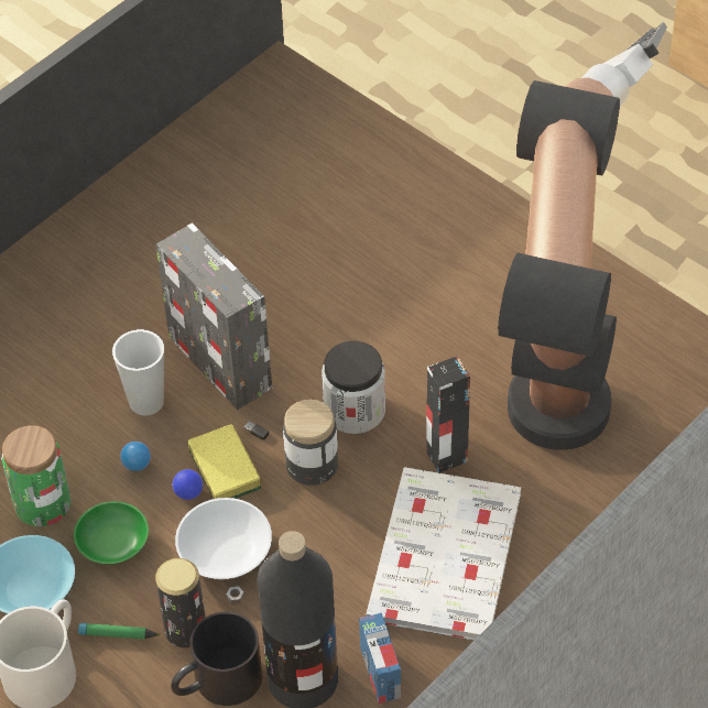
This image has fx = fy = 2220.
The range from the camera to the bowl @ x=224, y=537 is 289 cm.
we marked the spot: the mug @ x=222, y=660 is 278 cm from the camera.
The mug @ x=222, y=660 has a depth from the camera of 278 cm.
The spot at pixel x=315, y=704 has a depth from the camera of 273 cm.
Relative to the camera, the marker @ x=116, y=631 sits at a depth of 280 cm.
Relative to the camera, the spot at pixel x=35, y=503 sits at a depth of 287 cm.
